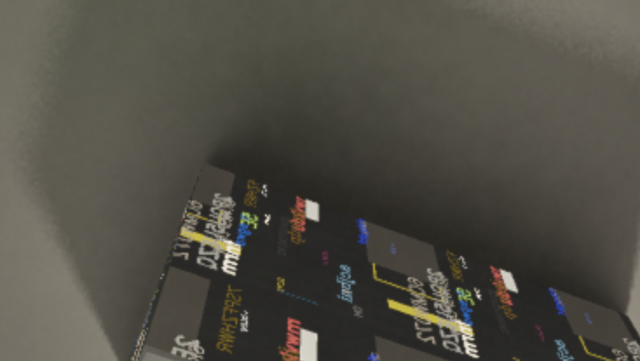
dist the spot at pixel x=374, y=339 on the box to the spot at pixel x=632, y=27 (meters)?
~0.108 m
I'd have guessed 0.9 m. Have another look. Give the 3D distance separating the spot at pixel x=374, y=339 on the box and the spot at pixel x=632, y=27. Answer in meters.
~0.108 m
